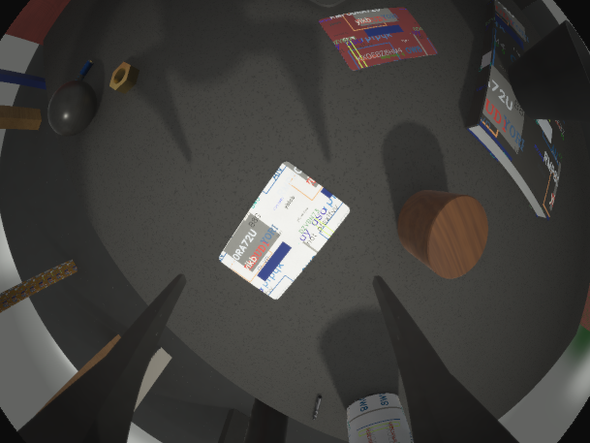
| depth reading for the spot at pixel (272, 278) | 0.15 meters |
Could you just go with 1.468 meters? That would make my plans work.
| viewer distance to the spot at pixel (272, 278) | 0.15 meters |
